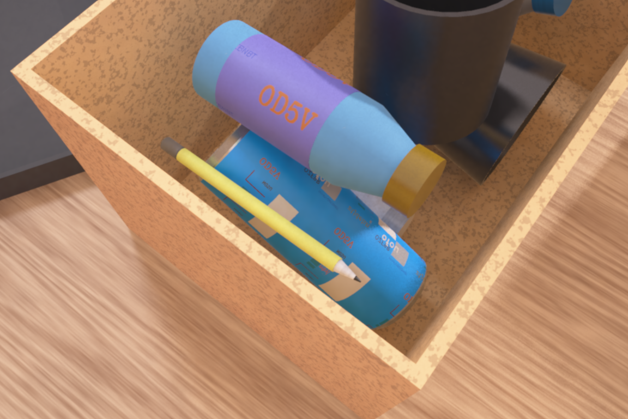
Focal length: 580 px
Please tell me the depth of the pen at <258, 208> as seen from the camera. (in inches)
10.8 inches.
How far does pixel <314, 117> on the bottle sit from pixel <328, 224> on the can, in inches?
2.8 inches.
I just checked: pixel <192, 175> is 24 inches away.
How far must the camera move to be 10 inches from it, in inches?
14 inches.
